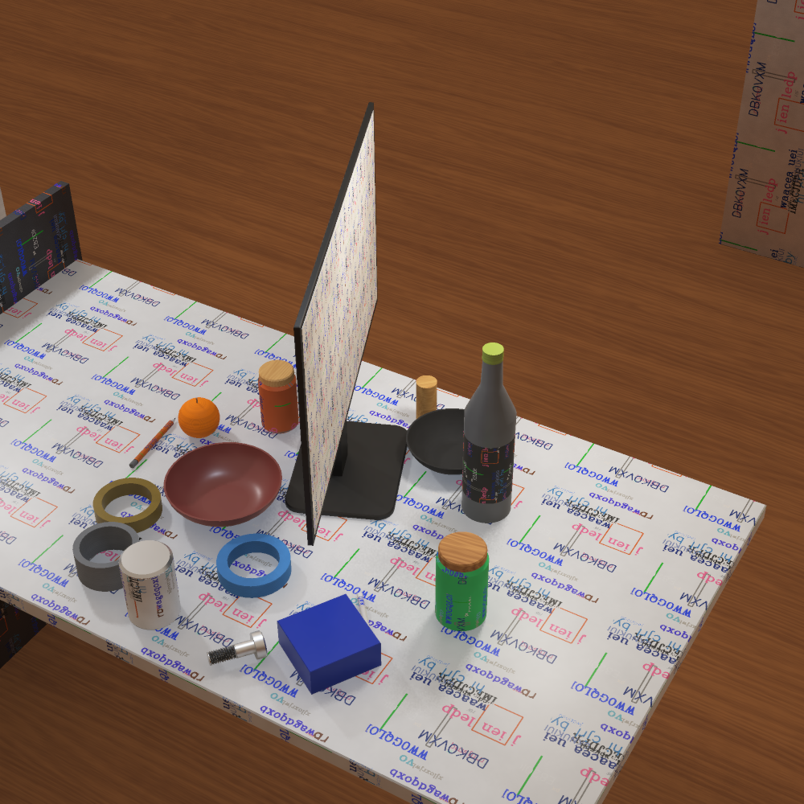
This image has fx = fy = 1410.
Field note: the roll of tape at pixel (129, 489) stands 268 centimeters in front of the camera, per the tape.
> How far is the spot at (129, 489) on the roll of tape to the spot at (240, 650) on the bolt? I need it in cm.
48 centimeters
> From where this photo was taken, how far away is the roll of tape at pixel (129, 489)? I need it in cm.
268 centimeters
